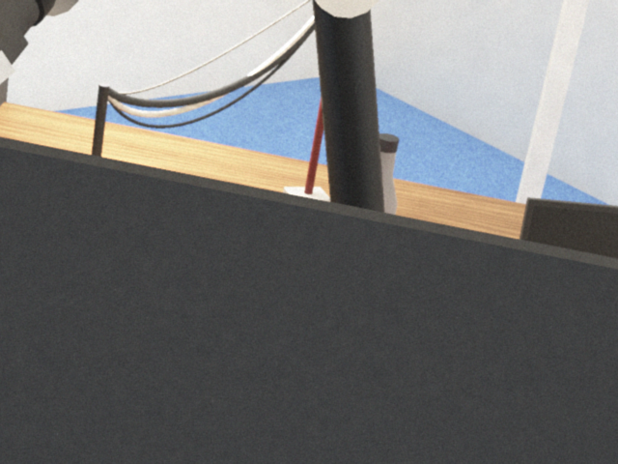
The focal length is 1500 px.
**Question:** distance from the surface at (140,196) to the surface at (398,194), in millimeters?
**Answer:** The vector from the surface at (140,196) to the surface at (398,194) has a length of 1349 mm.

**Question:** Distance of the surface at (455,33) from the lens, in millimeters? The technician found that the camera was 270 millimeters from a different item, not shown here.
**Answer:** The camera is separated from the surface at (455,33) by 4700 mm.

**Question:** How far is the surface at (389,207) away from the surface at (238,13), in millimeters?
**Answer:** As the crow flies, the surface at (389,207) to the surface at (238,13) is 2702 mm.

